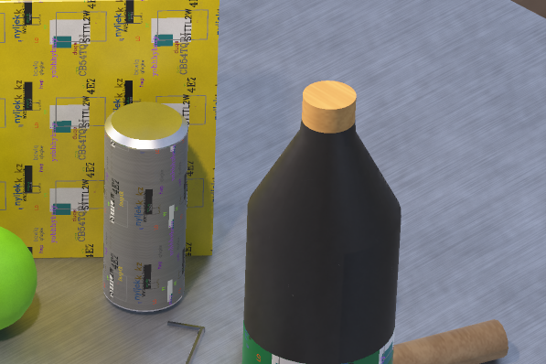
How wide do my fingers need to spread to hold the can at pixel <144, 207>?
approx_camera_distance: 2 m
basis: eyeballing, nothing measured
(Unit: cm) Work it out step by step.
Distance ~ 268.8 cm
Opposite edges: (103, 206), (186, 207)
Apparent size = sqrt((186 - 103)**2 + (207 - 206)**2) = 83 px
Focal length ~ 4210 px
True size = distance * apparent size / focal length = 268.8 * 83 / 4210 = 5.3 cm
